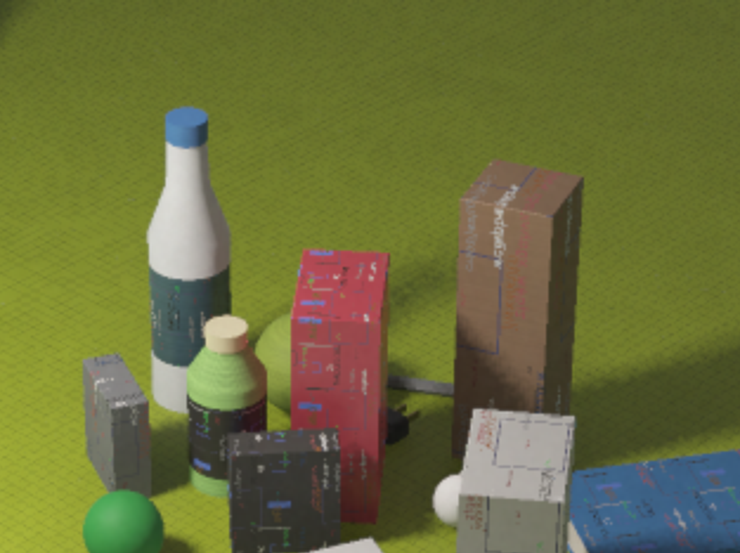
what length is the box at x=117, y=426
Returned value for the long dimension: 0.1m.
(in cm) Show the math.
True span ≈ 10.0 cm (your figure)
So the length is 10.0 cm.
